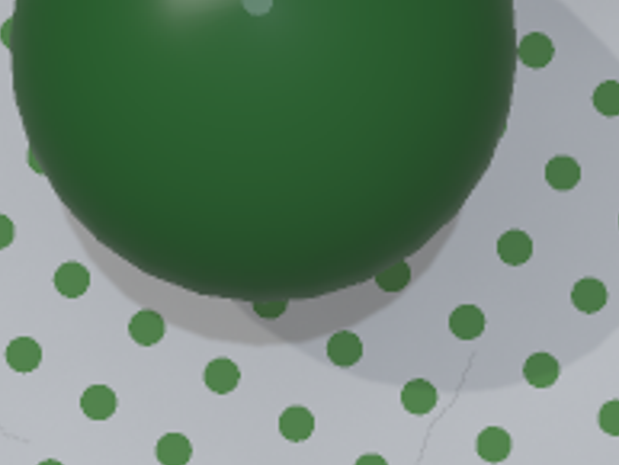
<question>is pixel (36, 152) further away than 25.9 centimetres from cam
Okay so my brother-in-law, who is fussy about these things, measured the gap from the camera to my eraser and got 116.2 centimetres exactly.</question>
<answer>No</answer>
